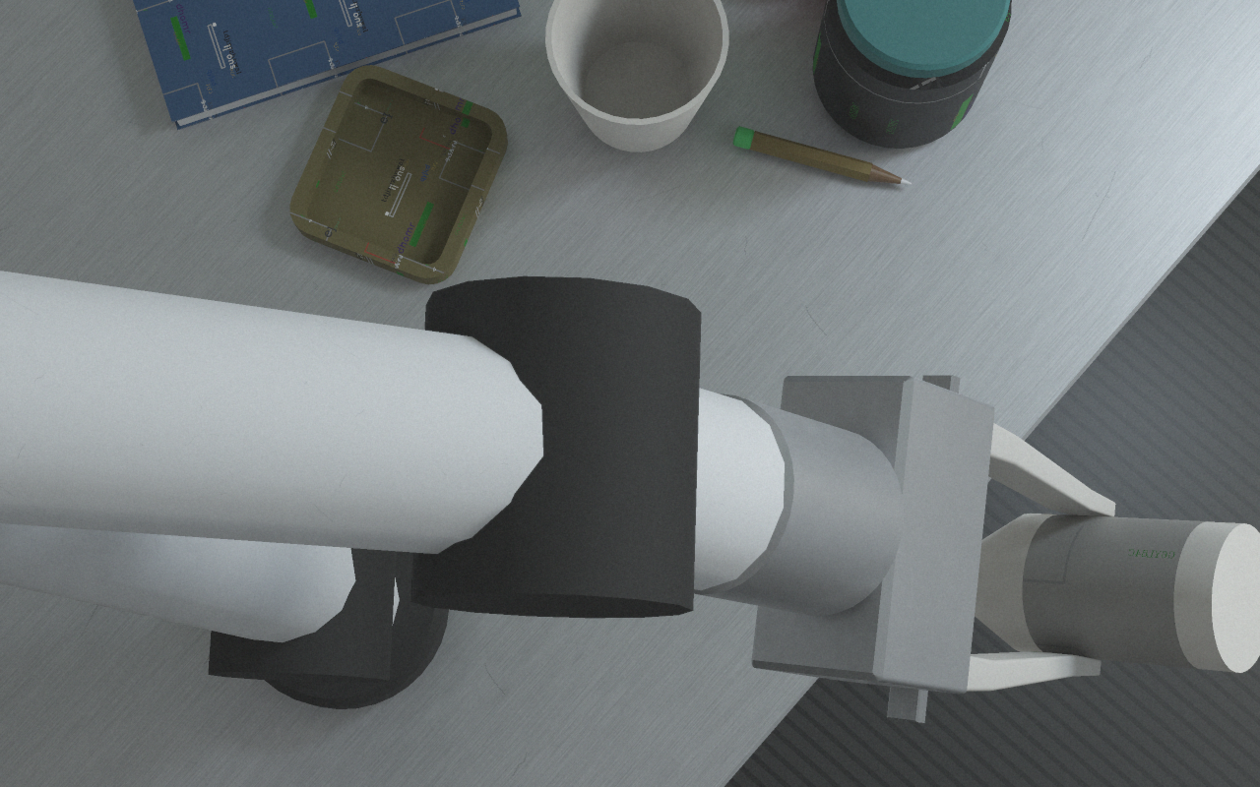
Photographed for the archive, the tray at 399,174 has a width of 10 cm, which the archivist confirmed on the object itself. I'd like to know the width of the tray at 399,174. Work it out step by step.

Physical span ≈ 10.0 cm (given)
There's nothing to calculate: the width is 10.0 cm.
